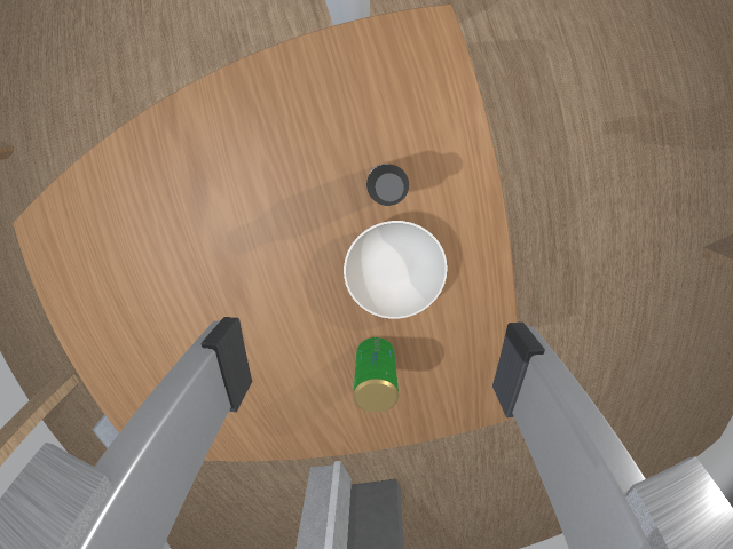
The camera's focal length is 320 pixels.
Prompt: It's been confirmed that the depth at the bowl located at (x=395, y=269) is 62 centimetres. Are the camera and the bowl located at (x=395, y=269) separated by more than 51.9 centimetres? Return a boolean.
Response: True

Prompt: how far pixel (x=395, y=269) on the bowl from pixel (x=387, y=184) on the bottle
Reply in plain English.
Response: I get 23.8 centimetres.

